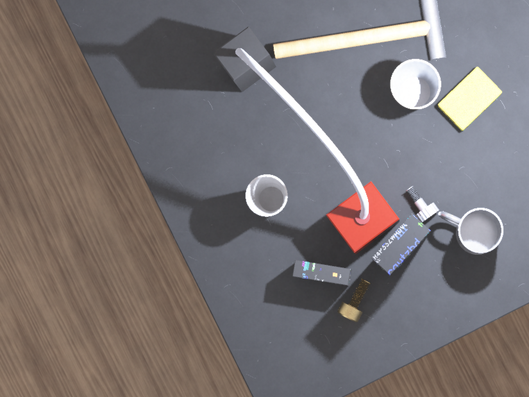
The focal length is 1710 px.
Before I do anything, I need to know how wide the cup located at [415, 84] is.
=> Around 0.08 m, I'd say.
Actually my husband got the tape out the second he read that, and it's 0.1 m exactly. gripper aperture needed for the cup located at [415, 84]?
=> 0.1 m
